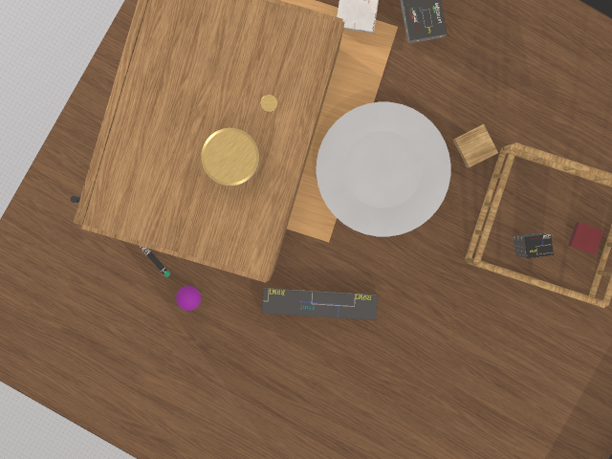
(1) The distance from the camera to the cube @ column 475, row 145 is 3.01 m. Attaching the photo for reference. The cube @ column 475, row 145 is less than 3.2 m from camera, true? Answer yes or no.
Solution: Yes
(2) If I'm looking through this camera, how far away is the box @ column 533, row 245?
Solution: 2.9 m
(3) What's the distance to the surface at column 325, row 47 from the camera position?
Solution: 2.6 m
